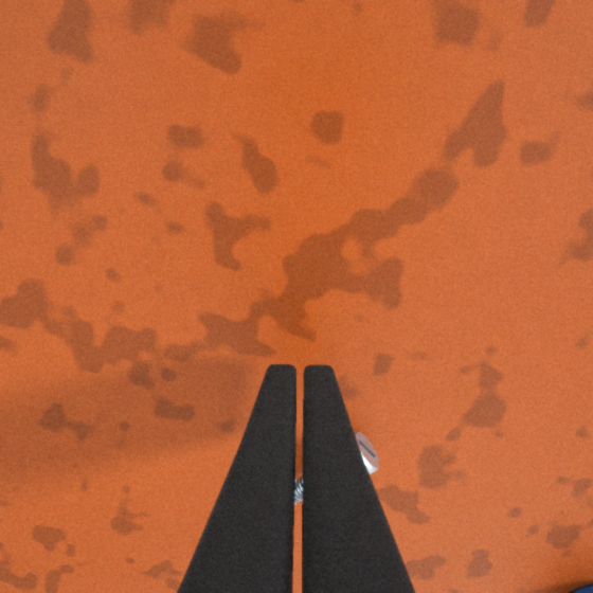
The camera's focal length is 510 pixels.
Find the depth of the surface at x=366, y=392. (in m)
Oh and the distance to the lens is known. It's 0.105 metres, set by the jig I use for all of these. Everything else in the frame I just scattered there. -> 0.105 metres.
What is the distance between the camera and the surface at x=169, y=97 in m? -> 0.08 metres.
